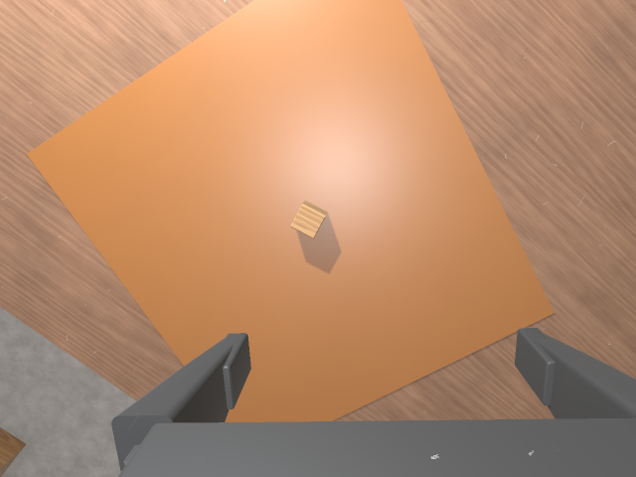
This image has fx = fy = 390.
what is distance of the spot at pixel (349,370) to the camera about 44.4 cm
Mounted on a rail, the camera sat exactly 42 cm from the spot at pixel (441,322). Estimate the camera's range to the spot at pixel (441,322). 42 cm
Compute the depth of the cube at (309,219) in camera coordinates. about 37.8 cm
